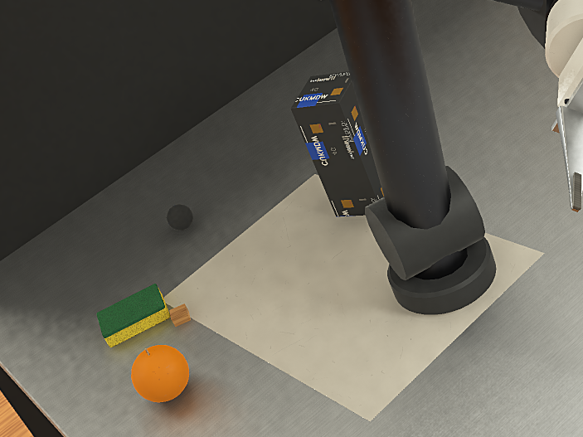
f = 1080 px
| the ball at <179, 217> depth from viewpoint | 1.6 meters |
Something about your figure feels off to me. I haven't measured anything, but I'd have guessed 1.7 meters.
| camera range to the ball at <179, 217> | 1.6 meters |
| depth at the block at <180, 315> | 1.43 meters |
